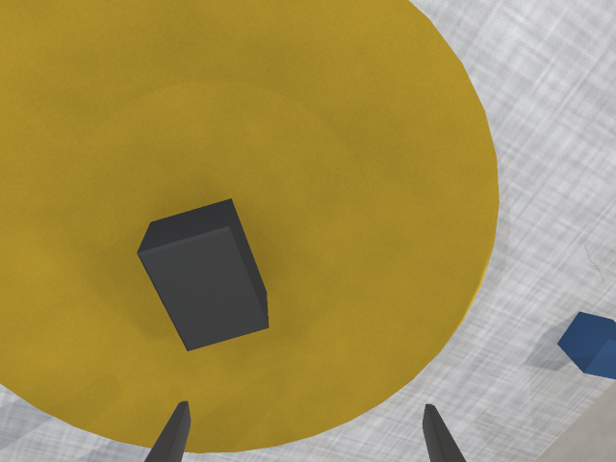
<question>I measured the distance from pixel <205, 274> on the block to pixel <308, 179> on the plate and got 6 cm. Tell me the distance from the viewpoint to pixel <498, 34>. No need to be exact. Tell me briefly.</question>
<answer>The depth is 19 cm.</answer>
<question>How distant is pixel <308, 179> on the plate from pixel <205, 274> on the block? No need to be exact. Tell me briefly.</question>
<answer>It comes to 6 cm.</answer>
